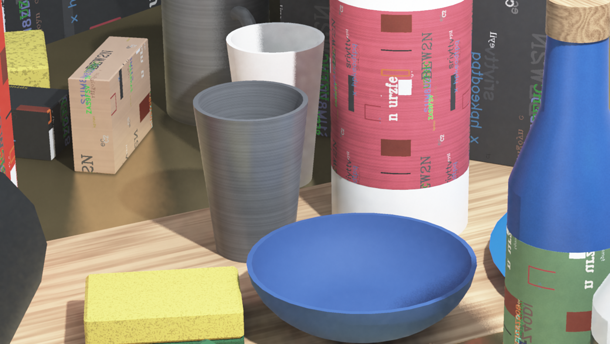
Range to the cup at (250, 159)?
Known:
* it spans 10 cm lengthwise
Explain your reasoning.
Physical span = 10.0 cm (as stated)
Endpoints: (247, 80), (271, 231)
Apparent span = sqrt((271 - 247)^2 + (231 - 80)^2) = 153 px
Focal length ≈ 1770 px
Distance = focal length * physical span / apparent span = 1770 * 10.0 / 153 = 115.7 cm
